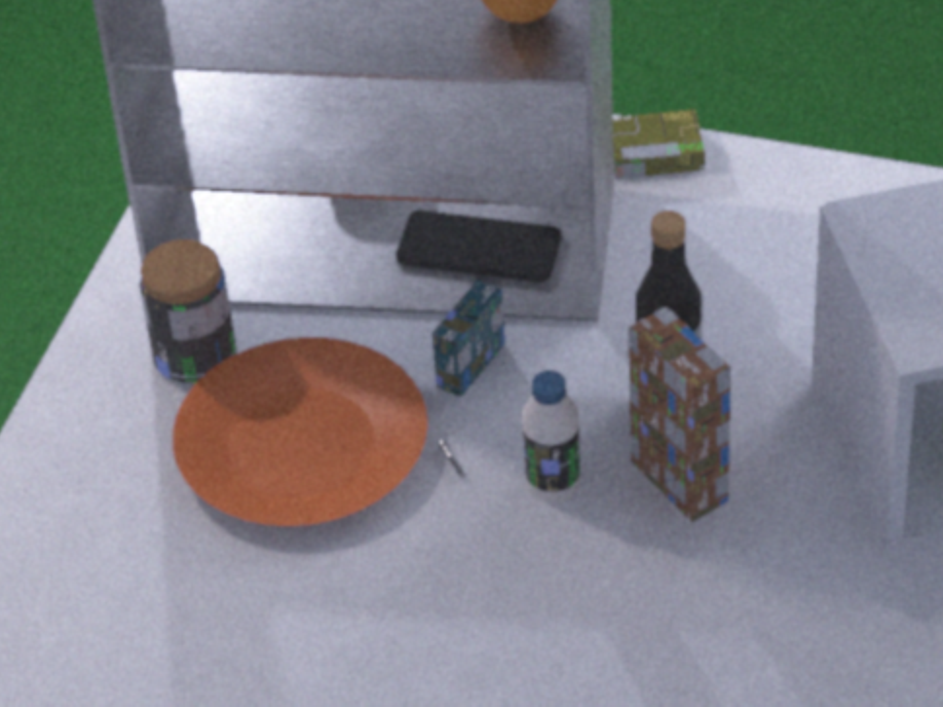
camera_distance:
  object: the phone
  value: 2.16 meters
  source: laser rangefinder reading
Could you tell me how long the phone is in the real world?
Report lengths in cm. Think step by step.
Depth ≈ 216.0 cm (from the question)
Endpoints: (402, 236), (556, 255)
Span in pixels = √((556 - 402)² + (255 - 236)²) = 155 px
Focal length ≈ 2830 px
Real span = depth · span in pixels / focal length = 216.0 · 155 / 2830 = 11.8 cm
